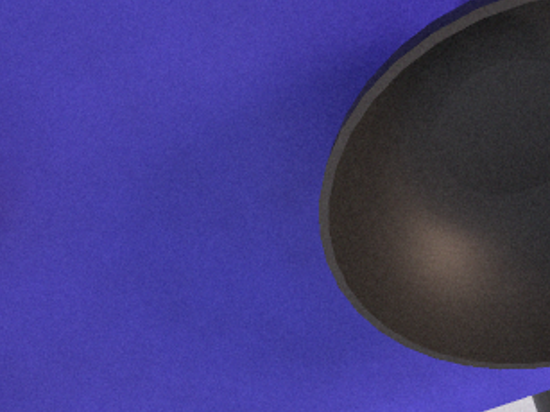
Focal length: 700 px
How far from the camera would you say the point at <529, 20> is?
about 21.9 centimetres
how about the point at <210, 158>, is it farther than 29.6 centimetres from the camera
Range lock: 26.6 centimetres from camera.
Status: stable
no
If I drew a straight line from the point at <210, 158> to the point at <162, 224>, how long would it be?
about 3.9 centimetres
